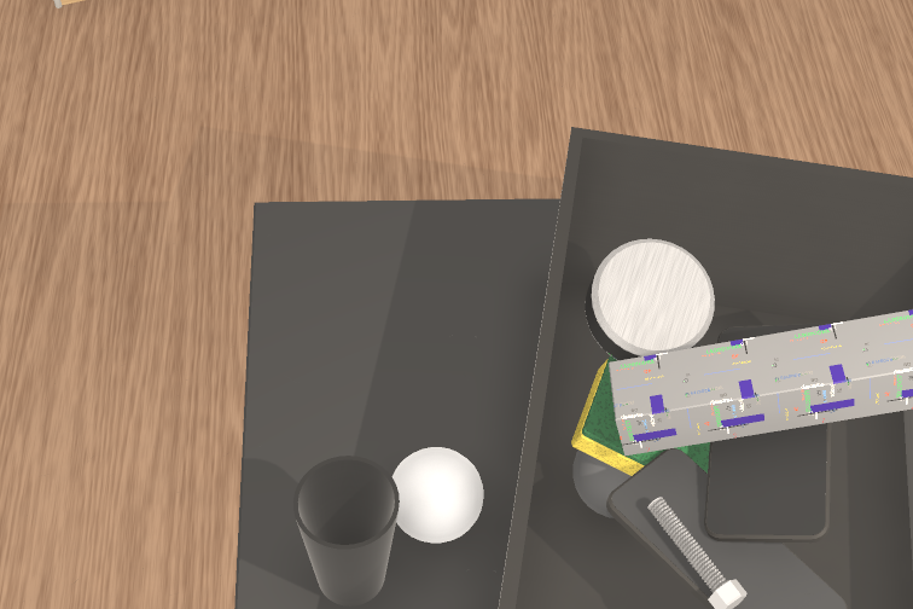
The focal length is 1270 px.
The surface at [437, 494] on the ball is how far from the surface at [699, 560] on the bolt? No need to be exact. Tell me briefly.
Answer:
Roughly 18 centimeters.
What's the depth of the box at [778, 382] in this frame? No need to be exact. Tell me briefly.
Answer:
Roughly 80 centimeters from the viewpoint.
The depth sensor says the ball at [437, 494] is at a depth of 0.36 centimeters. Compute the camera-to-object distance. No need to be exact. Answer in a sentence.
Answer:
I think there's been a mix-up: it looks like 86 centimeters, not 0.36 centimeters.
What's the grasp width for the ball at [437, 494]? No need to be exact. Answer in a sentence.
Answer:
It's about 6 centimeters across.
